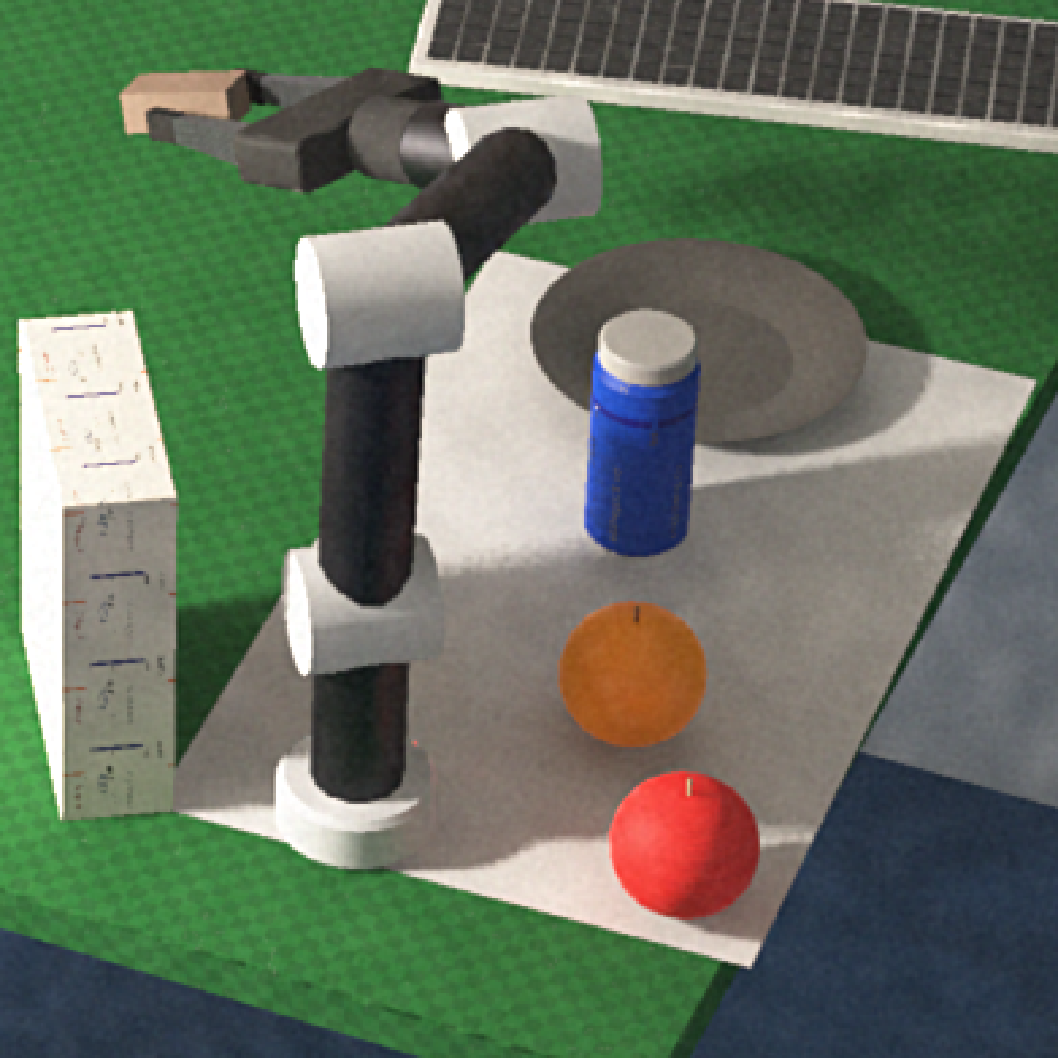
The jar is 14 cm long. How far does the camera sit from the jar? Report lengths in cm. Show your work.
True size = 14.0 cm (from the question)
Endpoints: (635, 556), (650, 313)
Apparent size = √((650 − 635)² + (556 − 313)²) = 243 px
Focal length ≈ 6490 px
Distance = focal length × true size / apparent size = 6490 × 14.0 / 243 = 373.9 cm
